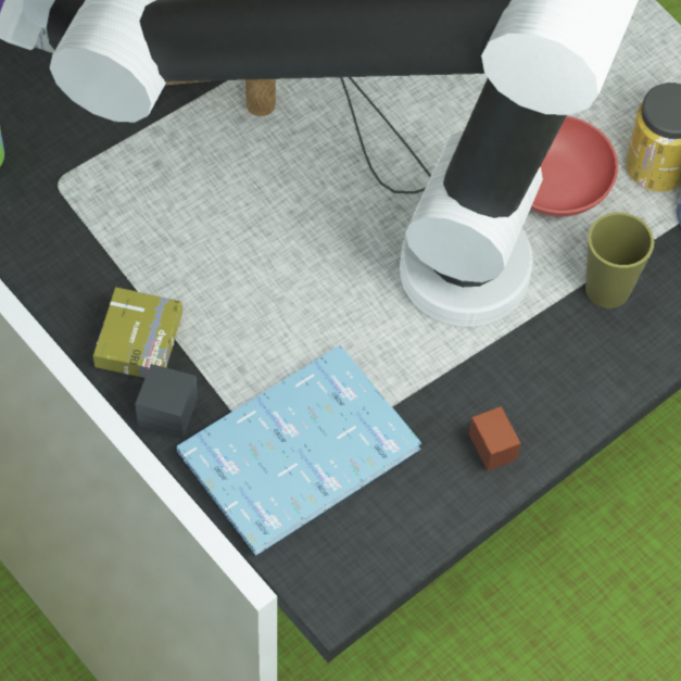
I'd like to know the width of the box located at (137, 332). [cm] 7 cm.
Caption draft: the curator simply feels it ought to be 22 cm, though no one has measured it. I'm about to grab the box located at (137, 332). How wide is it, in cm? 7 cm.
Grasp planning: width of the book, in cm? 14 cm.
